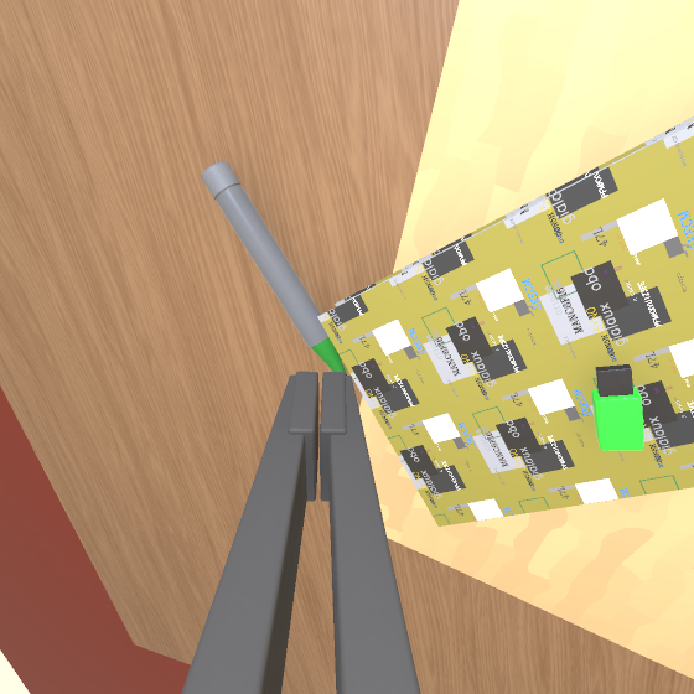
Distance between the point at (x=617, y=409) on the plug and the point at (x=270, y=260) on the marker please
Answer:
17.9 cm
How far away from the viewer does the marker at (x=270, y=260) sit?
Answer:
22.6 cm
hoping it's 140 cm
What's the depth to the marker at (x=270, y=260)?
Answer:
22.6 cm
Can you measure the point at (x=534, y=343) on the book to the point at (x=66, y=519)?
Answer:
281.1 cm
